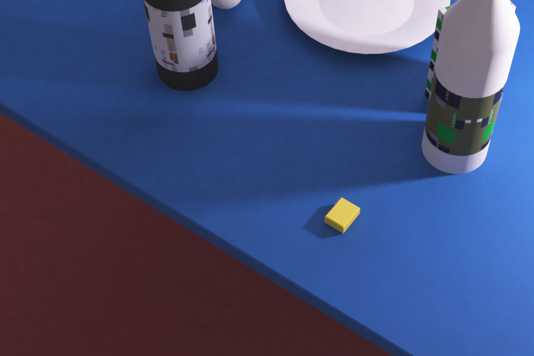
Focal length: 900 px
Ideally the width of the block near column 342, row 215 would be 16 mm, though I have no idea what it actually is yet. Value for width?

32 mm

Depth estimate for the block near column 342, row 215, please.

1137 mm

